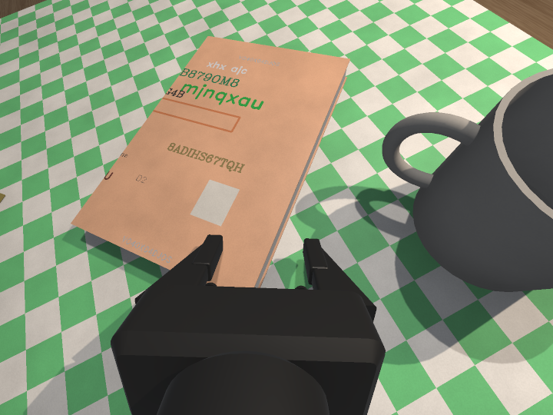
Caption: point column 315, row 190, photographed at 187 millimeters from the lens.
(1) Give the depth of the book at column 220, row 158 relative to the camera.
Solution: 186 millimeters.
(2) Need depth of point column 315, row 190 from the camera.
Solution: 187 millimeters.
